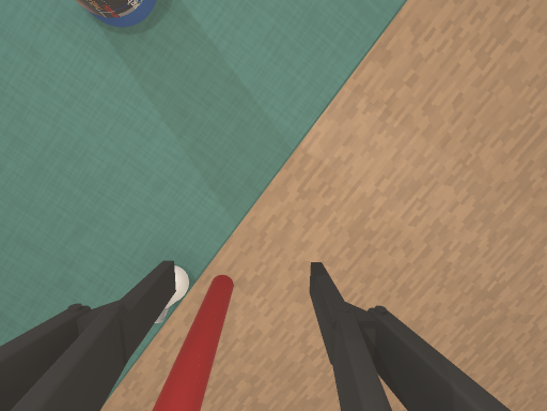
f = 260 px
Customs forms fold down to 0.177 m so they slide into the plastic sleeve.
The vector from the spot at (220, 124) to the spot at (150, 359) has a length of 1.207 m.
